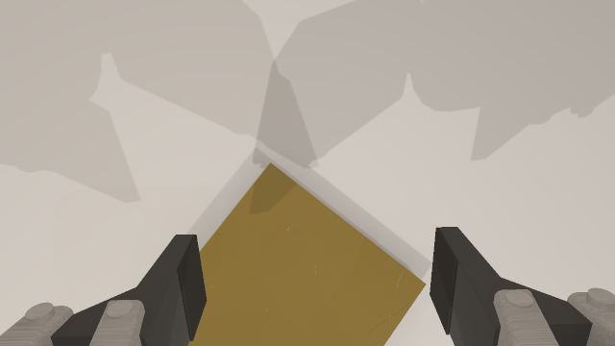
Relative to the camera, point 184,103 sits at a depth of 146 millimetres.
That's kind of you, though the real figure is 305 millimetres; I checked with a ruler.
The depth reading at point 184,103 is 305 millimetres.
